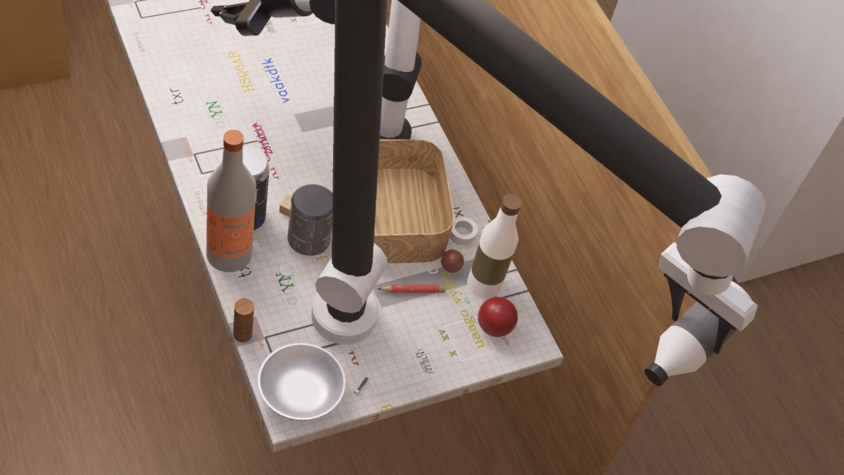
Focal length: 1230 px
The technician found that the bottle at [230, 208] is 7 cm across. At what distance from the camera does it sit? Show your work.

Real size = 7.0 cm (your figure)
Endpoints: (207, 200), (254, 201)
Apparent size = sqrt((254 - 207)^2 + (201 - 200)^2) = 47 px
Distance from the camera = focal length * real size / apparent size = 1230 * 7.0 / 47 = 183.2 cm
